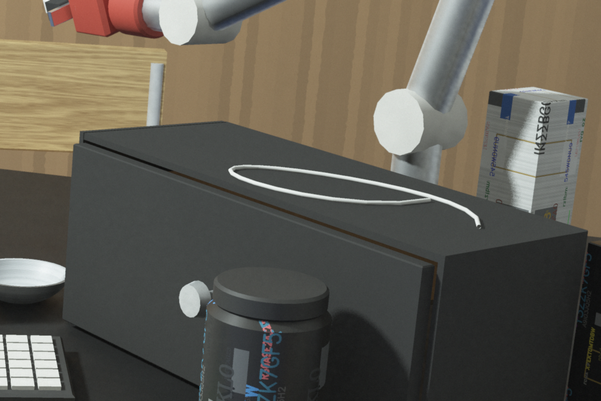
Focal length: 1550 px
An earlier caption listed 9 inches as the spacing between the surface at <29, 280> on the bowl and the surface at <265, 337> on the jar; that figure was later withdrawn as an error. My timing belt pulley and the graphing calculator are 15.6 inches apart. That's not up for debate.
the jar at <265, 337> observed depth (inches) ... 38.2
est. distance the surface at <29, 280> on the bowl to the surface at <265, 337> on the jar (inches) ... 18.7
